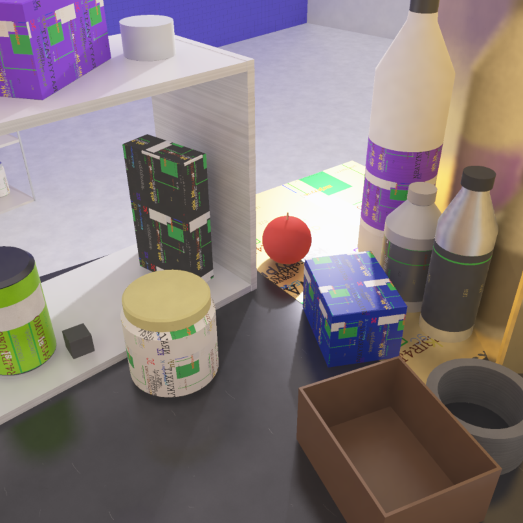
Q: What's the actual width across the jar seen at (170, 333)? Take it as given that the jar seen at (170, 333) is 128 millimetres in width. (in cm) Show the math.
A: Physical span ≈ 12.8 cm, as given
Answer: 12.8 cm
